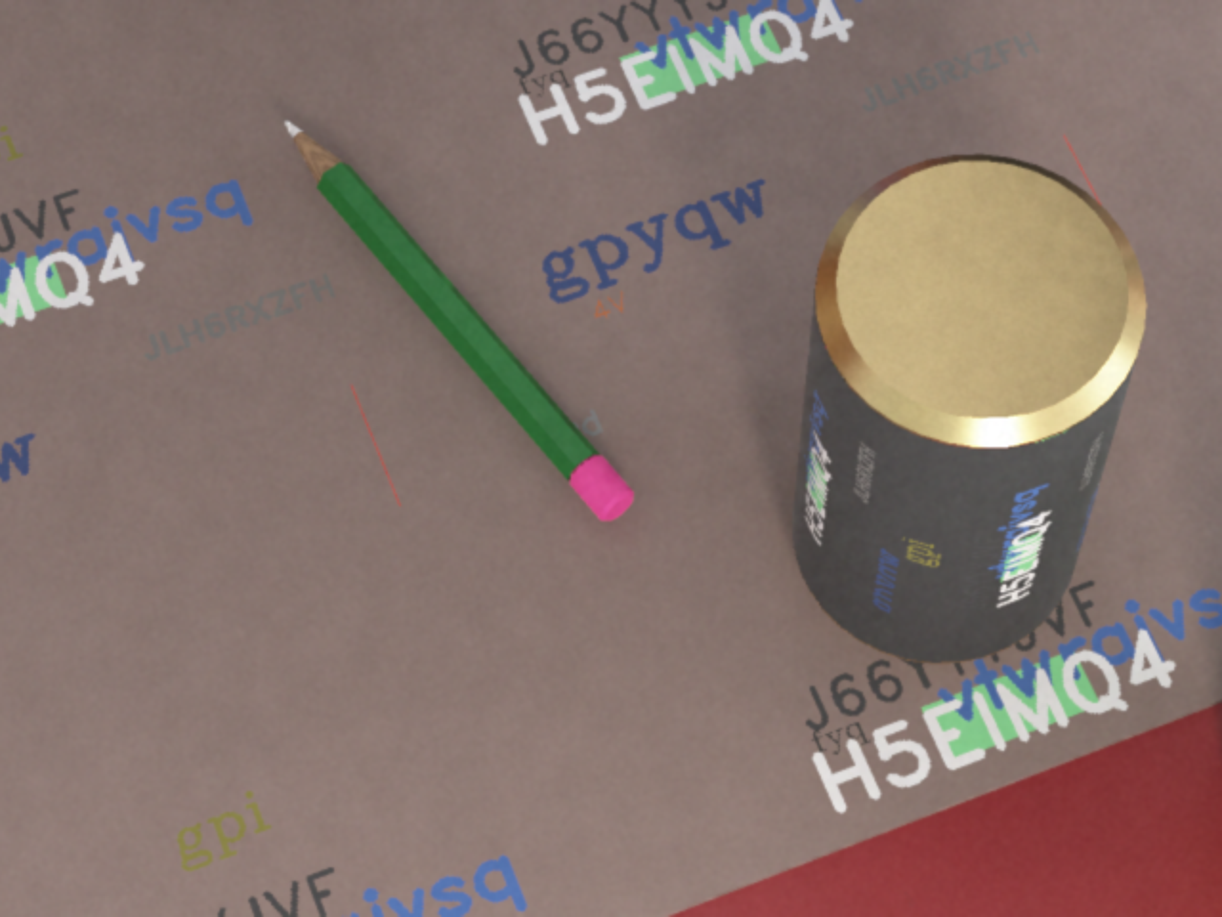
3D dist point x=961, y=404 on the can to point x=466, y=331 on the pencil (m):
0.17
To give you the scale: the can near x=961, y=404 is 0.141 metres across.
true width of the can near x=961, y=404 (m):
0.141
